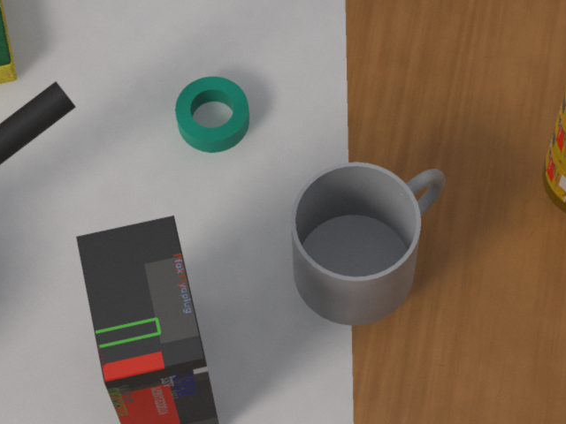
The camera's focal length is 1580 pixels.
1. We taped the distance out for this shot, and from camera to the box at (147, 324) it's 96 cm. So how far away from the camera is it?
96 cm.
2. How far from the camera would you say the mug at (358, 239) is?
Depth: 114.2 cm.
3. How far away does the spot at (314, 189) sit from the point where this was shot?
108.4 cm from the camera.
